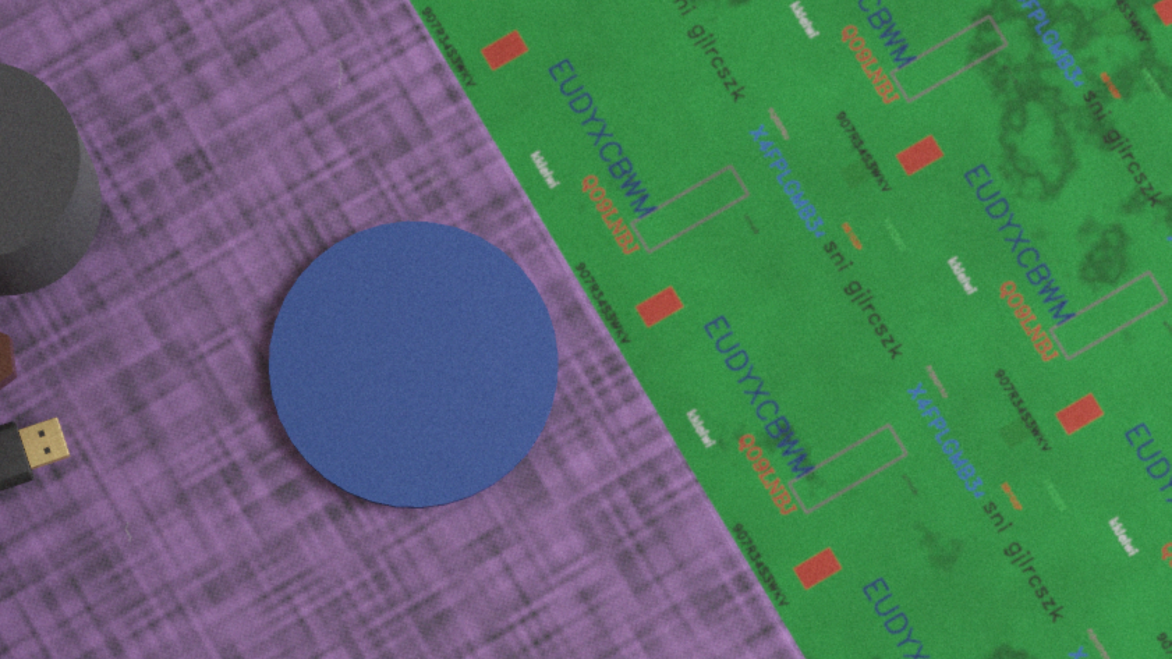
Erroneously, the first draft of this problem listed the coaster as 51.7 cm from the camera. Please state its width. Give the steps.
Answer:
Distance ≈ 112.1 cm
Edges: (269, 365), (556, 365)
Size in the image = 556 − 269 = 287 px
Focal length ≈ 3800 px
Actual size = distance × size in the image / focal length = 112.1 × 287 / 3800 = 8.5 cm
